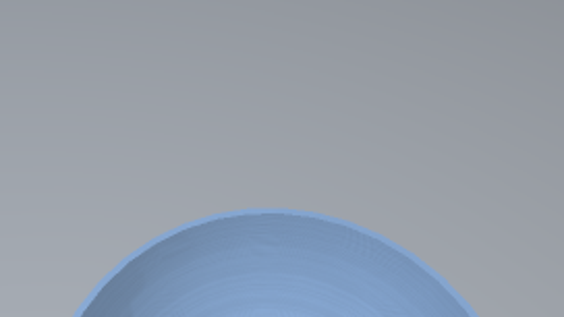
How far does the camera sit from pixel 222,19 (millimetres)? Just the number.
428

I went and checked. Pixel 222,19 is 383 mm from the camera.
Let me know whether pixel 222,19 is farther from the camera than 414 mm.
no

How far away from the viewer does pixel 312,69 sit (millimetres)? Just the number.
352

